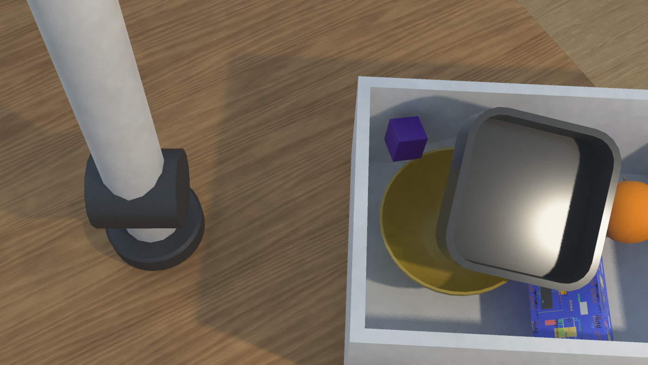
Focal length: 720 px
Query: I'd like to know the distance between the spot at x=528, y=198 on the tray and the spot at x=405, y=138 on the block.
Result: ~14.8 cm
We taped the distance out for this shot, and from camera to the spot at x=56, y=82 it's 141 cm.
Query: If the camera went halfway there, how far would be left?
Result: Going by the figure you gave, it's 70.5 cm.
